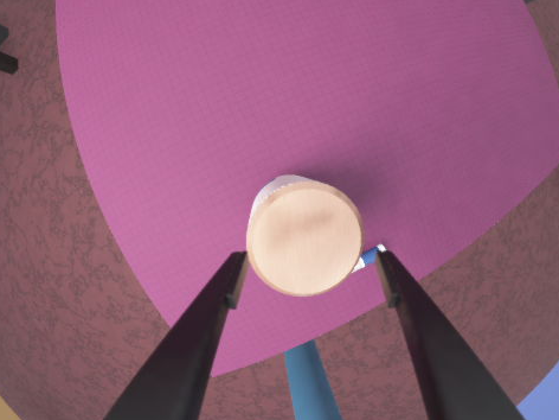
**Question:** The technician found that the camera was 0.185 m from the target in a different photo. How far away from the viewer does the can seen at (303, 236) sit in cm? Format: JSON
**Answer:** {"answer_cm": 15.1}

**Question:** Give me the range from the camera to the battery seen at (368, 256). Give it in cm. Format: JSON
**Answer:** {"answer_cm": 26.1}

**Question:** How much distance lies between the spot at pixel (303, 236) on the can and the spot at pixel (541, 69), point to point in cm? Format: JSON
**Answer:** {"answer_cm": 54.6}

